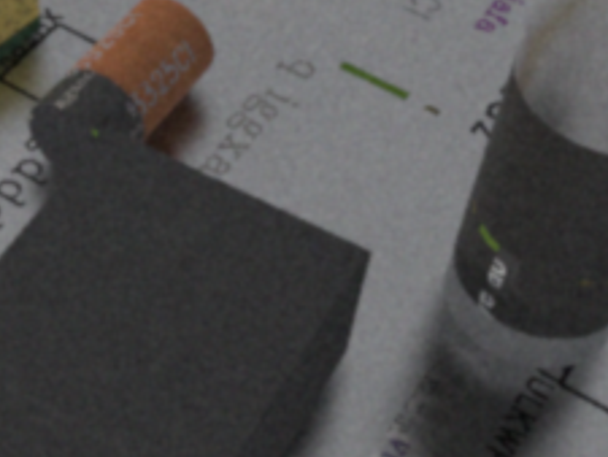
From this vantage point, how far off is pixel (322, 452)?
40.4 centimetres.
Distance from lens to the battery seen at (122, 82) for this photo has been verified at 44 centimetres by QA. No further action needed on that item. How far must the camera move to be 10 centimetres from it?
34 centimetres.
